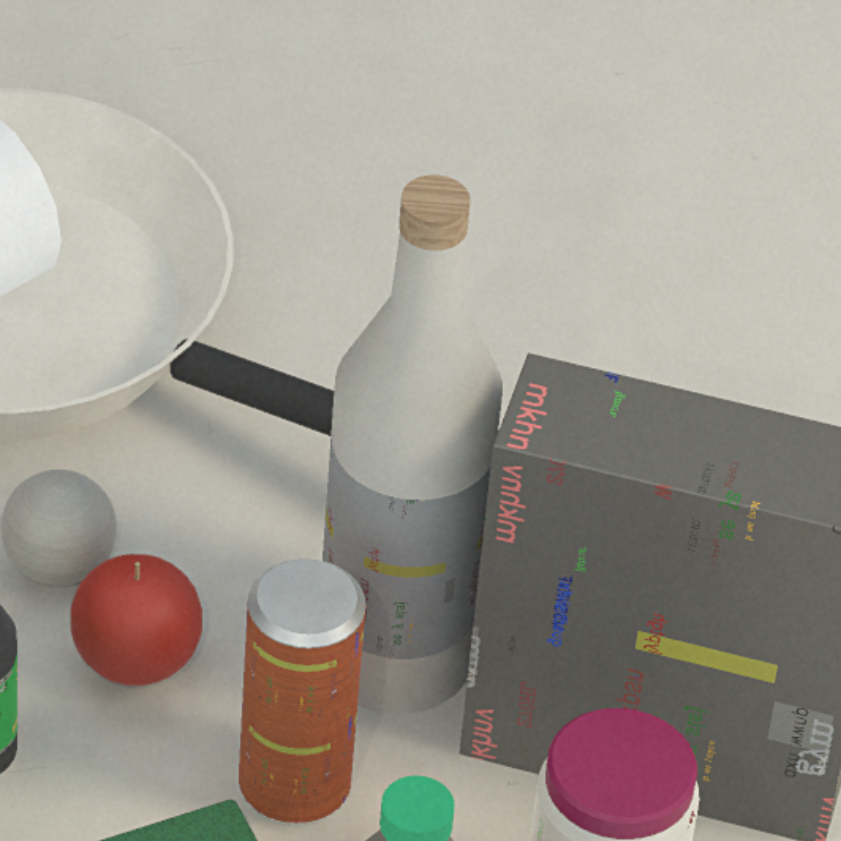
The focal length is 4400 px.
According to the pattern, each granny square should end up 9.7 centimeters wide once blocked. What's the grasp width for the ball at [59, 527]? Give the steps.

Depth ~ 212.5 cm
Edges: (17, 567), (98, 485)
Apparent span = sqrt((98 - 17)**2 + (567 - 485)**2) = 115 px
Real span = depth * apparent span / focal length = 212.5 * 115 / 4400 = 5.6 cm
